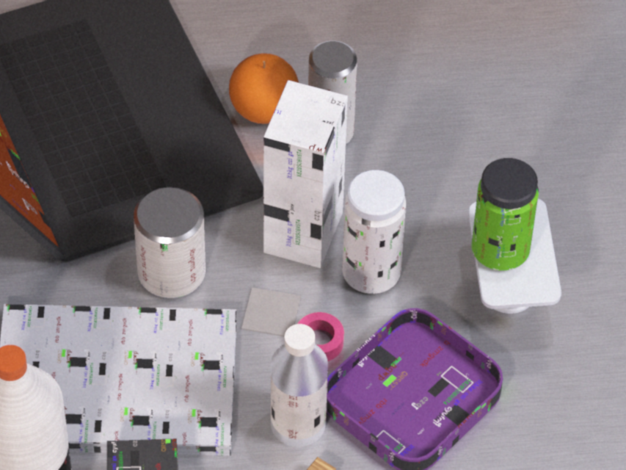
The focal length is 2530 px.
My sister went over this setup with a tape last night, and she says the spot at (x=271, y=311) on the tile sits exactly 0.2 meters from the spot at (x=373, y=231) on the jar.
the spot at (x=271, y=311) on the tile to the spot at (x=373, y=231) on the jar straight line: 0.2 meters.
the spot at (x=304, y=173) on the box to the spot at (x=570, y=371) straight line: 0.44 meters.
